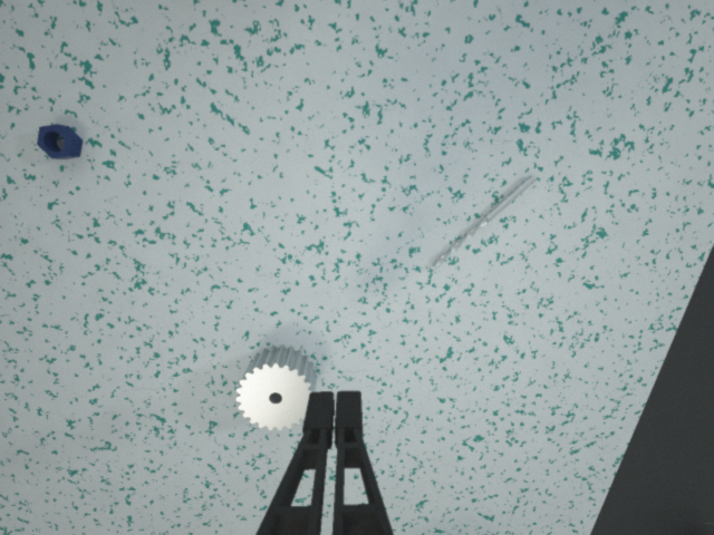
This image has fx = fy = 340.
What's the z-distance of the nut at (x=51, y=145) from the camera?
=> 14.4 centimetres
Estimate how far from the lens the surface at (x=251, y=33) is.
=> 14 centimetres
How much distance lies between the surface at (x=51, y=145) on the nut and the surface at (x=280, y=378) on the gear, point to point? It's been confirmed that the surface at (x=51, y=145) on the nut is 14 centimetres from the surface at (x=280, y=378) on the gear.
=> 14 centimetres
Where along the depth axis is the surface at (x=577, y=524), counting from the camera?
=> 21.7 centimetres
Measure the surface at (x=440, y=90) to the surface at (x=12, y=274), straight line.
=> 21.4 centimetres
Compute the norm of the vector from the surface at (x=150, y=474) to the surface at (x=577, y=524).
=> 26.5 centimetres
